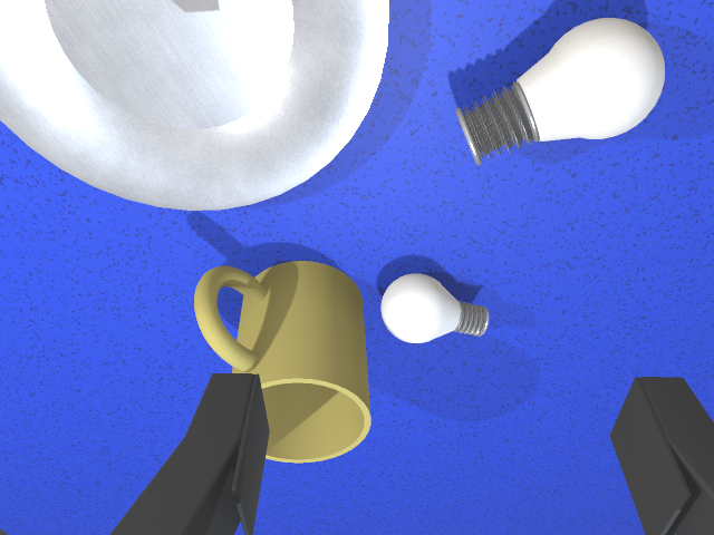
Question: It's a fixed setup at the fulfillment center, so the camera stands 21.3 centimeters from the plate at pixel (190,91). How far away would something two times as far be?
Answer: 42.6 centimeters

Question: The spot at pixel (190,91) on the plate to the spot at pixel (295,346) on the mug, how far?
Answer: 10.4 centimeters

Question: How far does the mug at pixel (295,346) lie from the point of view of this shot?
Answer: 23.3 centimeters

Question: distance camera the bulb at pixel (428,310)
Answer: 25.7 centimeters

